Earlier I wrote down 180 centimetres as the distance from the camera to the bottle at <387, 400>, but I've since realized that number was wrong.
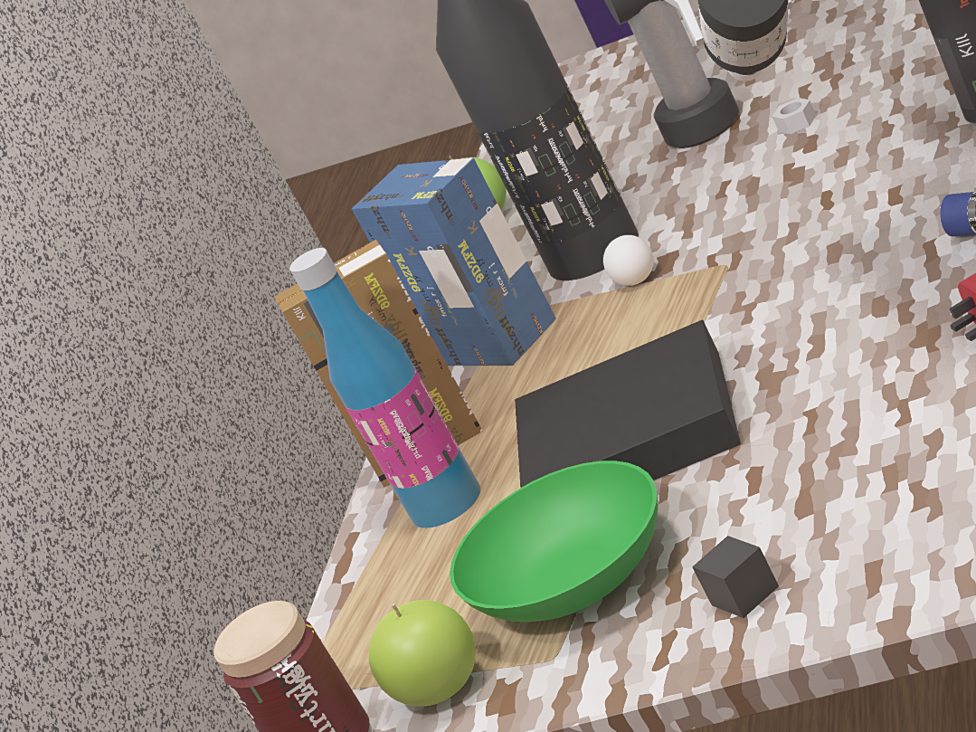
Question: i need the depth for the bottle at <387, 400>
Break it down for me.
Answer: Real span ≈ 5.9 cm
Opposite edges: (344, 405), (414, 366)
Span in pixels = √((414 - 344)² + (405 - 366)²) = 80 px
Focal length ≈ 2210 px
Depth = focal length · real span / span in pixels = 2210 · 5.9 / 80 = 163.0 cm
